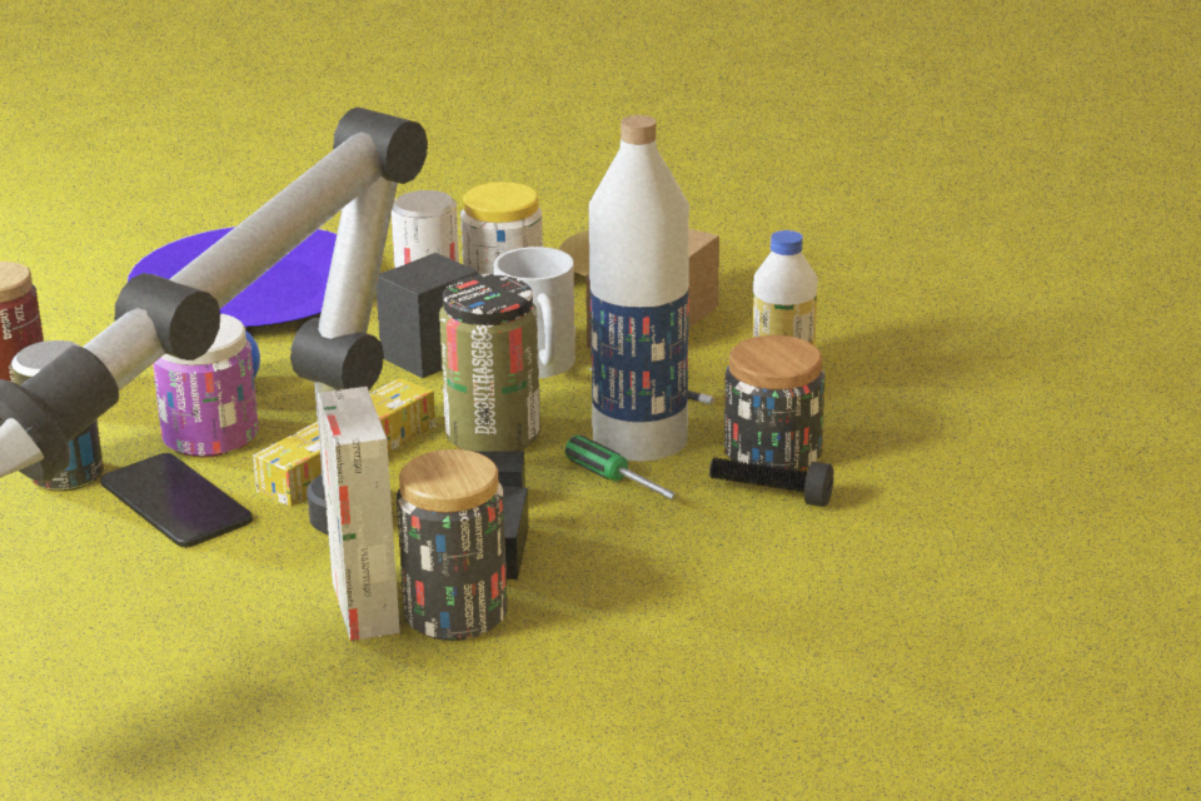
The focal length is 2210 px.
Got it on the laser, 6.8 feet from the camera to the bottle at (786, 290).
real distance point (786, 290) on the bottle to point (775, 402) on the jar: 0.6 feet
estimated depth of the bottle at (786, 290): 6.8 feet
